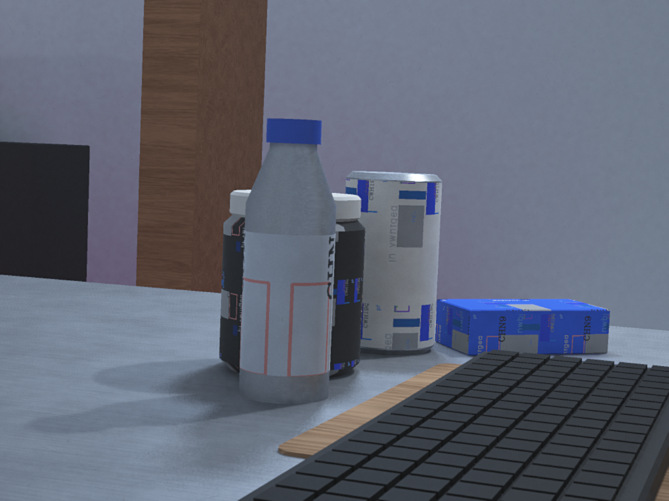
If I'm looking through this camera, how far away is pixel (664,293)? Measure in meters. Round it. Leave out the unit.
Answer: 5.88
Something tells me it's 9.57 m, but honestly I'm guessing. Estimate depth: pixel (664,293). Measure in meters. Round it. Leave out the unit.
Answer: 5.88
